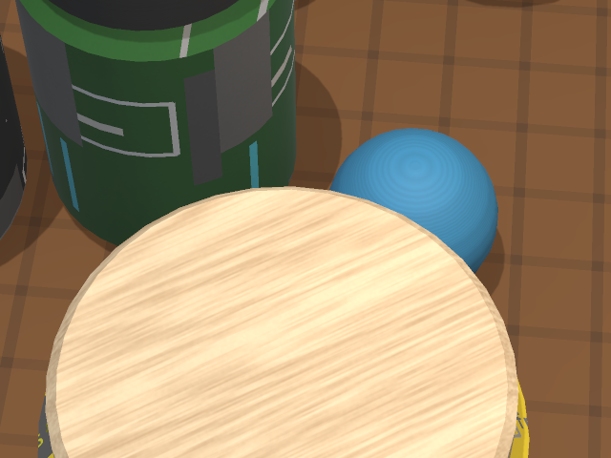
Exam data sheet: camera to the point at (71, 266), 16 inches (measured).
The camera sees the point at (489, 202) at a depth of 15 inches.
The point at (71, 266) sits 16 inches from the camera.
